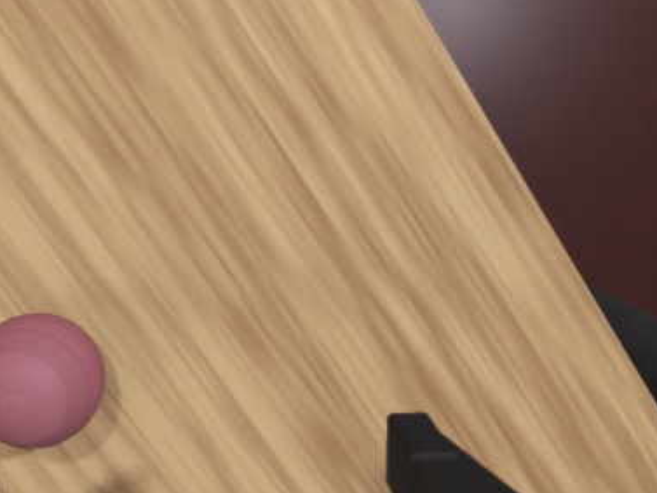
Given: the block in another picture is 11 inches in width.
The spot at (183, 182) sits 9 inches from the camera.
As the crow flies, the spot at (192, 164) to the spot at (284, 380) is 3 inches.
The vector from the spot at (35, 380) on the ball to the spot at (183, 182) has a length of 3 inches.
